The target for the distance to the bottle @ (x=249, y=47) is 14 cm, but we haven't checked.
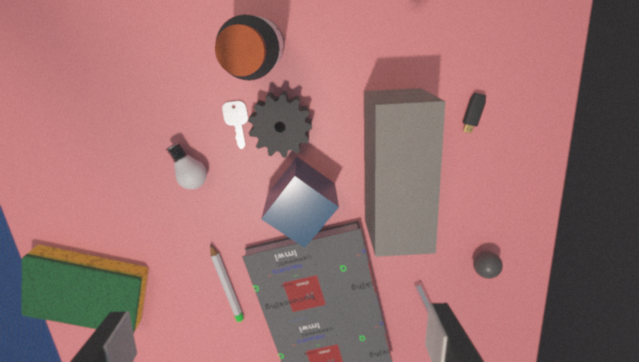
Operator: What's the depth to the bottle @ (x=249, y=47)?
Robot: roughly 24.4 cm
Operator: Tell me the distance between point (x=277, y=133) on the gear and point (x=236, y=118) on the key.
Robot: roughly 4.4 cm
